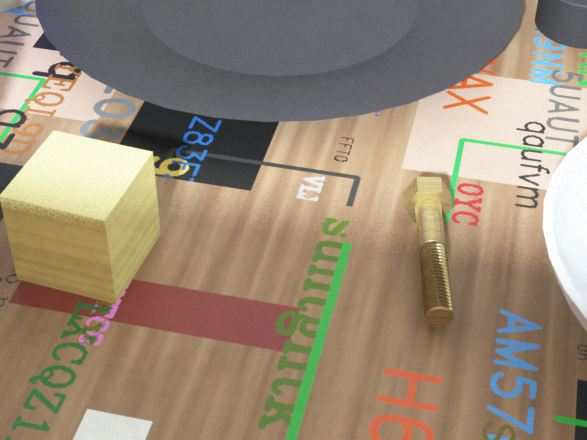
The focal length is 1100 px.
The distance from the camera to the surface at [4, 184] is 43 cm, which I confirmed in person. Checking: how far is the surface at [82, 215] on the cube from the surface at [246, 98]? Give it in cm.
about 11.8 cm
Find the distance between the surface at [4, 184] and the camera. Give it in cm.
43 cm
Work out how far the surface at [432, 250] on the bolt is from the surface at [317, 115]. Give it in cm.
about 8.5 cm
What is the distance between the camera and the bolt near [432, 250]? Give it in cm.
about 38.5 cm
